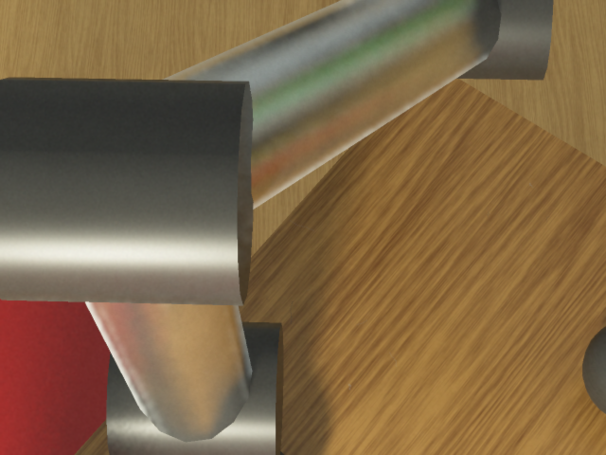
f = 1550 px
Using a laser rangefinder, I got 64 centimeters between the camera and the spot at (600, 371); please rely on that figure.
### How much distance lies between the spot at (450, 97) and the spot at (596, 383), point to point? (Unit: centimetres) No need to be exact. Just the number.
18

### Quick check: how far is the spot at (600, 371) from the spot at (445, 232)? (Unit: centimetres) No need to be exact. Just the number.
11

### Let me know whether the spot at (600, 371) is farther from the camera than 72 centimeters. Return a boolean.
False

